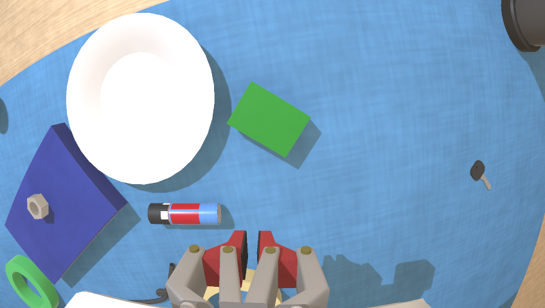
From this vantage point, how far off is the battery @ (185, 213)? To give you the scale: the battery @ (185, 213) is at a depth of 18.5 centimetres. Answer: 18.5 centimetres
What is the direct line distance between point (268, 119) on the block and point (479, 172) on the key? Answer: about 21.6 centimetres
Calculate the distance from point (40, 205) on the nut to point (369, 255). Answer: about 30.7 centimetres
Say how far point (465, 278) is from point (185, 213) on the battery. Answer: about 33.7 centimetres
